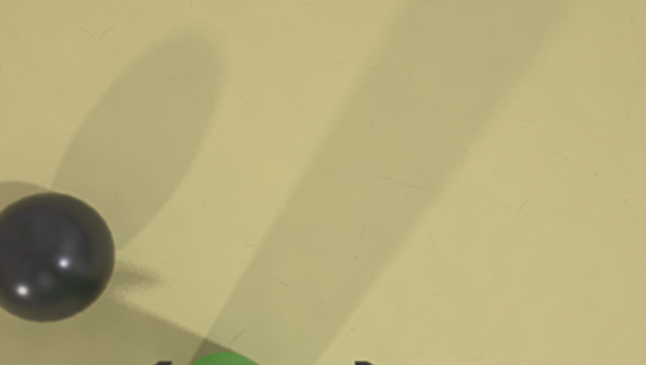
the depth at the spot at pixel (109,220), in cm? 24.8
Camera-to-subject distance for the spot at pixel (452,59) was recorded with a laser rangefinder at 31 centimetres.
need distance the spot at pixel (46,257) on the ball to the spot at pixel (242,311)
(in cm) 10.4
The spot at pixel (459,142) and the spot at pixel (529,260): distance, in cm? 7.3
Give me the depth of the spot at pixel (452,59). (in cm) 31
